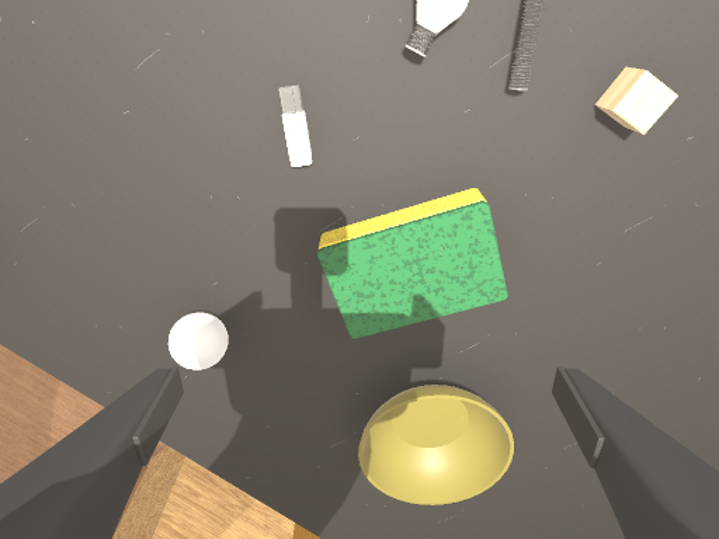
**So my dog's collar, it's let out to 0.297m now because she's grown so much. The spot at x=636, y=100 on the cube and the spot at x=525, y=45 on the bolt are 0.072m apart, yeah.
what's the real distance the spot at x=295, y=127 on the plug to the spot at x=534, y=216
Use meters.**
0.177m.

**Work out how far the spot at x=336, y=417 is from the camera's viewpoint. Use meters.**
0.426m.

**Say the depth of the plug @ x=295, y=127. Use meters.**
0.296m.

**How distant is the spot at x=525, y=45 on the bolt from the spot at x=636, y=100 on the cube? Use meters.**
0.072m.

